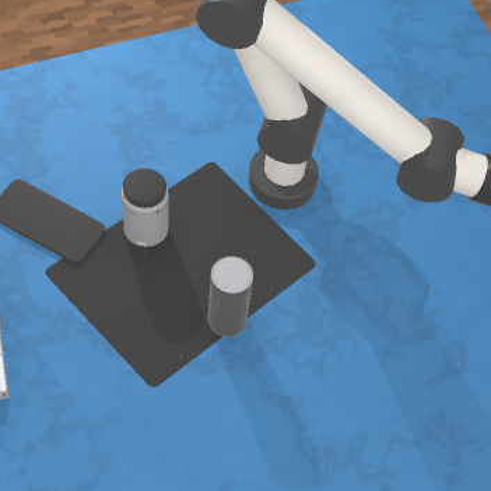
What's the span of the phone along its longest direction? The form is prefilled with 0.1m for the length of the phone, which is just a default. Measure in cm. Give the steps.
Depth ~ 145.2 cm
Endpoints: (0, 195), (93, 246)
Apparent size = sqrt((93 - 0)**2 + (246 - 195)**2) = 106 px
Focal length ~ 1050 px
Actual size = depth * apparent size / focal length = 145.2 * 106 / 1050 = 14.7 cm
